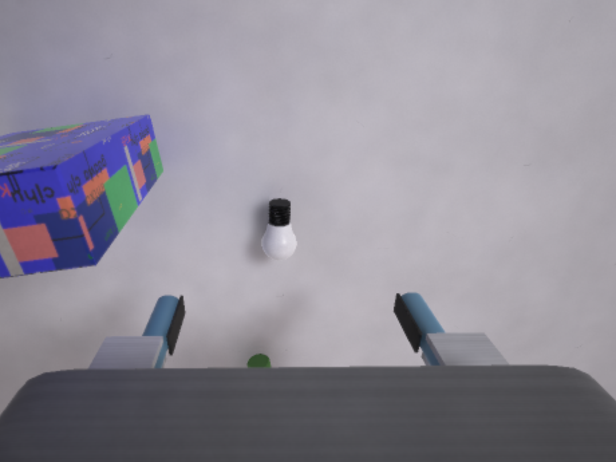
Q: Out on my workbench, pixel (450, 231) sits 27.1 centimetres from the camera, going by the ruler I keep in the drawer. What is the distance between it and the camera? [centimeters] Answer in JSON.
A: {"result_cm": 27.1}
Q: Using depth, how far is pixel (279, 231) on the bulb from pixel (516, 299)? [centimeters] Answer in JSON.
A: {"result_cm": 21.1}
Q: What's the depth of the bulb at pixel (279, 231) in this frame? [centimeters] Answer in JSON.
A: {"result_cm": 22.4}
